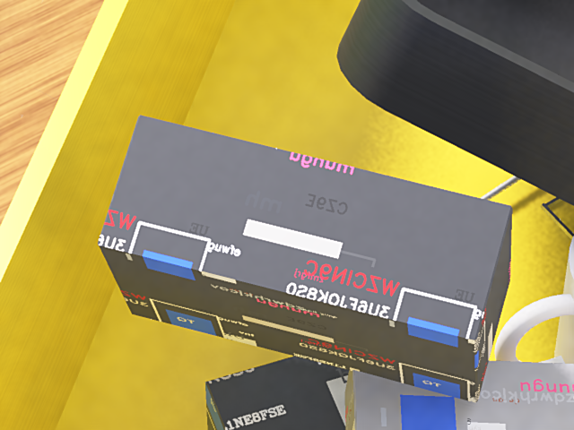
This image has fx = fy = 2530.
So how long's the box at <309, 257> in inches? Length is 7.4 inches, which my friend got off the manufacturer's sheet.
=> 7.4
